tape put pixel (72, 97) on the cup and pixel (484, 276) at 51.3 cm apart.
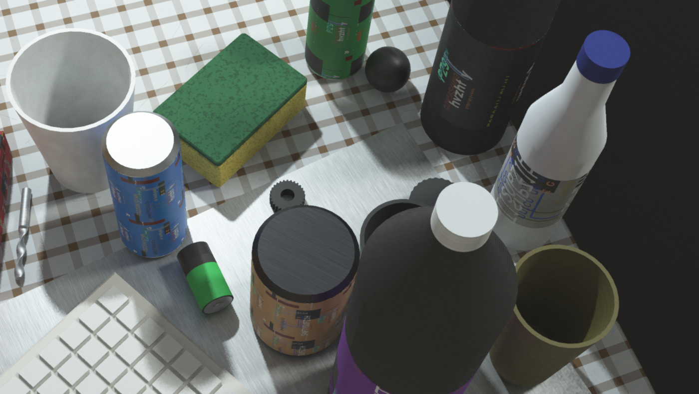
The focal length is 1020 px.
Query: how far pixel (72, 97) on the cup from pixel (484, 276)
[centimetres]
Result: 51.3 cm
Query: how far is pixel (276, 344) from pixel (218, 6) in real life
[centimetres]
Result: Straight line: 39.8 cm.
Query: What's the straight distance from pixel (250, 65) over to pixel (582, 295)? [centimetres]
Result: 38.9 cm
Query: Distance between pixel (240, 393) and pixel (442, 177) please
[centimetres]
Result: 30.1 cm
